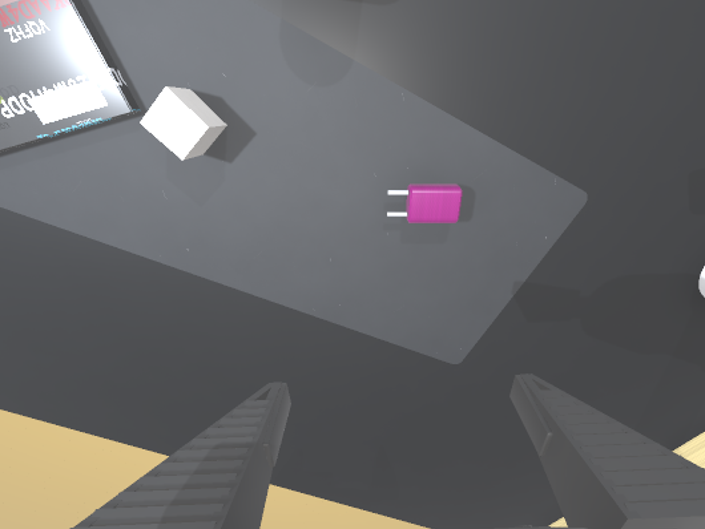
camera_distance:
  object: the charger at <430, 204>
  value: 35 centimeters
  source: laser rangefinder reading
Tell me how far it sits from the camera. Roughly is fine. 35 centimeters
